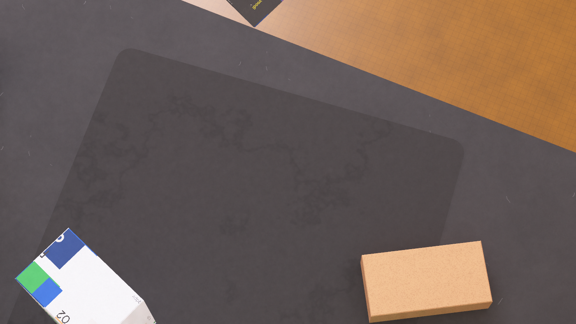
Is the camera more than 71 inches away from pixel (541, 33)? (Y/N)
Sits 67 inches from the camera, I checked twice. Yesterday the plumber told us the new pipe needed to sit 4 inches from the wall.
N.
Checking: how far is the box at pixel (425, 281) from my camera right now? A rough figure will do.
Around 37 inches.
